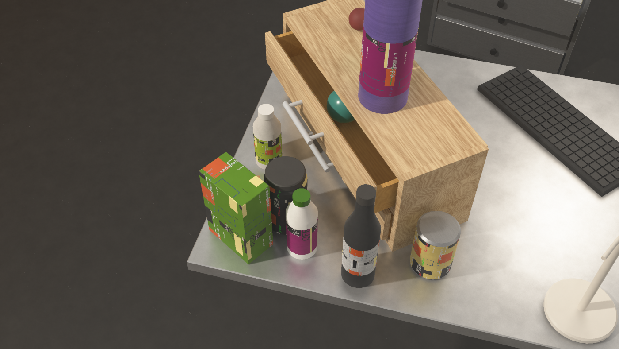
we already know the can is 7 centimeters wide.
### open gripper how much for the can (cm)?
7 centimeters

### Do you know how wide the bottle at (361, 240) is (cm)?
5.9 centimeters

